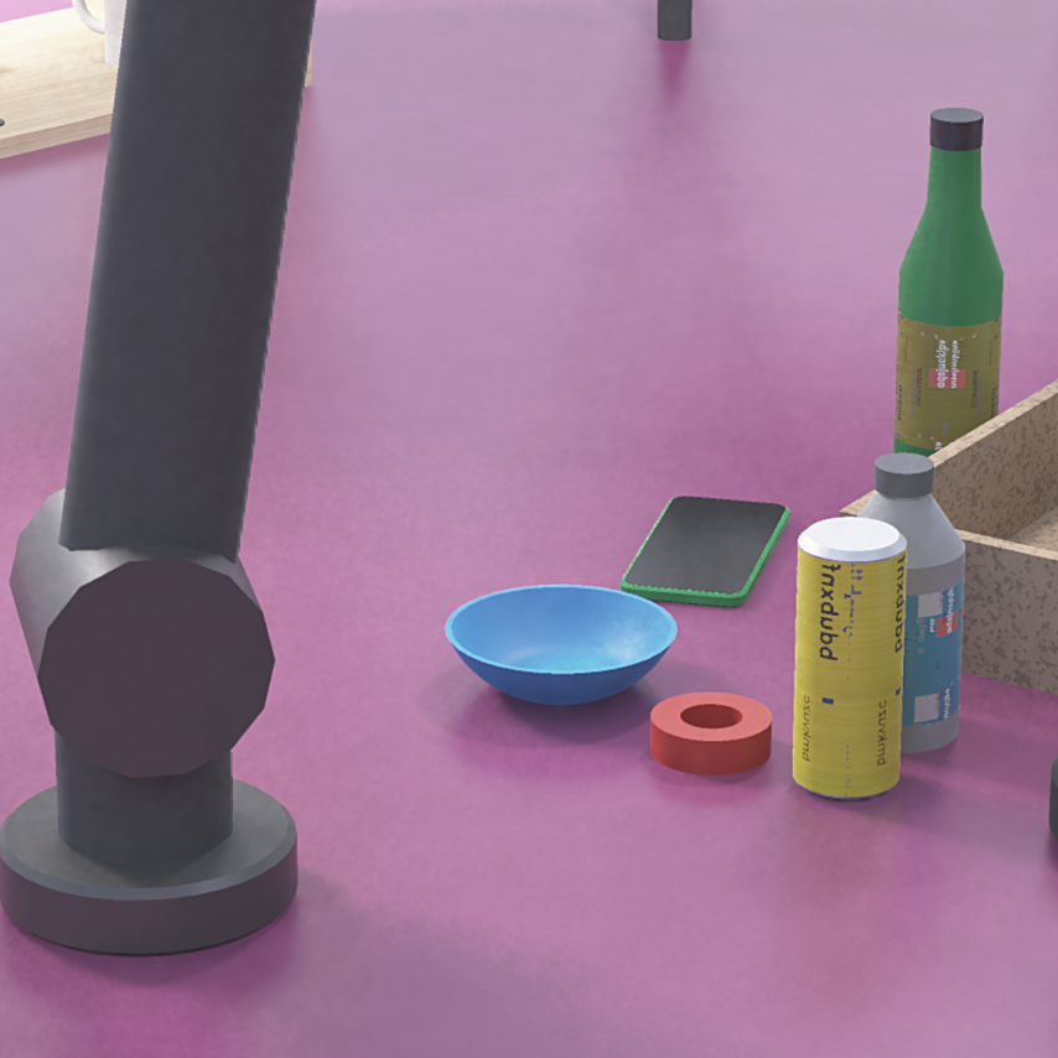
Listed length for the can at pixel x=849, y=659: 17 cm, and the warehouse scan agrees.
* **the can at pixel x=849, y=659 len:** 17 cm.
